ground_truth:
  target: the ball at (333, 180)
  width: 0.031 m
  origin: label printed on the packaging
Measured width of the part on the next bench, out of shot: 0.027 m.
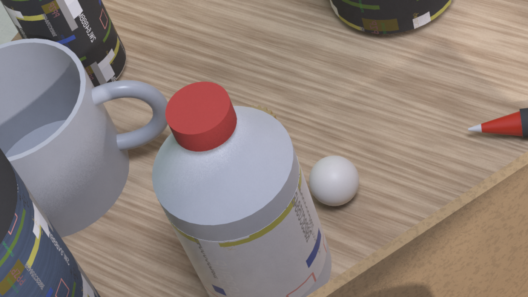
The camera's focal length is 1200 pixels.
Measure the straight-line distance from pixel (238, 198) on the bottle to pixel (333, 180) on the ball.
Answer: about 0.123 m
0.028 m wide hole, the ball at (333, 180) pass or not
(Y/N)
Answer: N
